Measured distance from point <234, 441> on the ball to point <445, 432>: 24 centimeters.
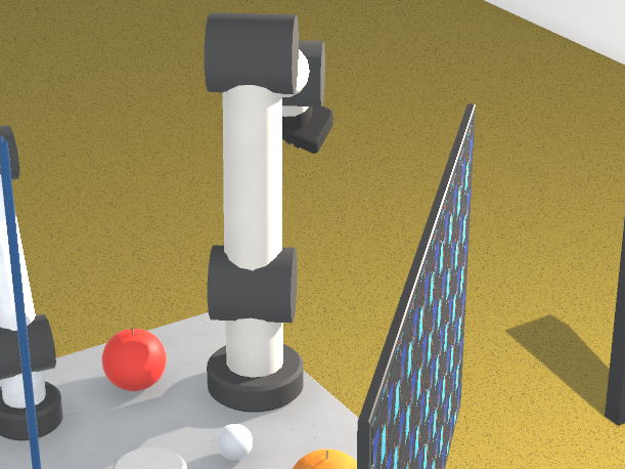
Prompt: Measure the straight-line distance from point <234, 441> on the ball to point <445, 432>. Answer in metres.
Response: 0.24 meters

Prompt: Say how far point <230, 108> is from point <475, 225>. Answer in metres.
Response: 2.25 meters

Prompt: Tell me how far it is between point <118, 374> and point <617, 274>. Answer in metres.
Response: 2.08 meters

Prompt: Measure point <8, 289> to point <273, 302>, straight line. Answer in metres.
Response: 0.25 meters

